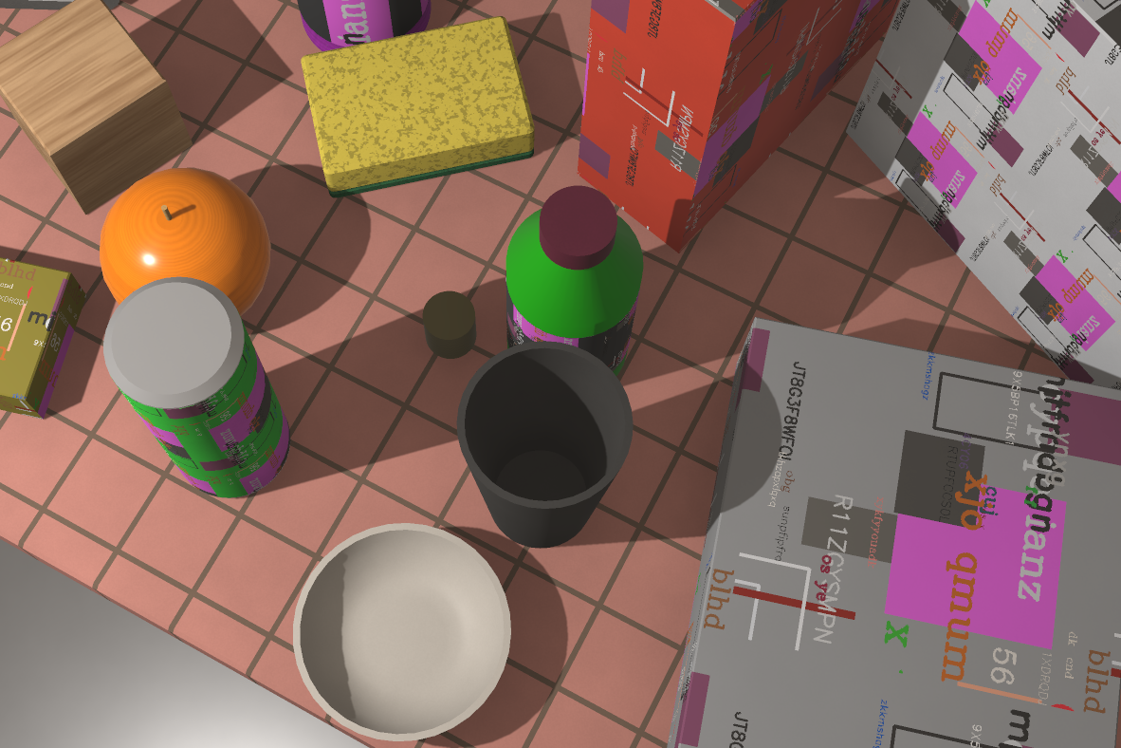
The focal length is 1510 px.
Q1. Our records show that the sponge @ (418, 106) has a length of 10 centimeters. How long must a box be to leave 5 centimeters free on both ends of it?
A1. 20 centimeters.

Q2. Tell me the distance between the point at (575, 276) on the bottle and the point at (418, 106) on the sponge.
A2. 16.4 centimeters.

